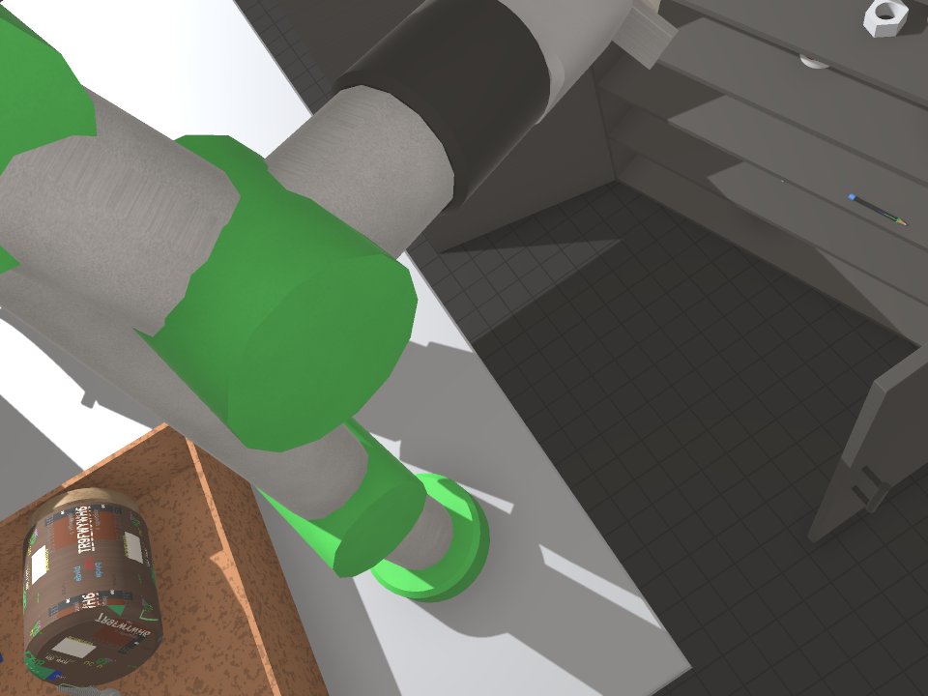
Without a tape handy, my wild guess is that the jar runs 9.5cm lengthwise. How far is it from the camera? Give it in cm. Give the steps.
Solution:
Actual size ≈ 14.1 cm
Edge pixels: (90, 488), (94, 685)
Size in pixels = √((94 − 90)² + (685 − 488)²) = 197 px
Focal length ≈ 850 px
Distance = focal length × actual size / size in pixels = 850 × 14.1 / 197 = 60.8 cm
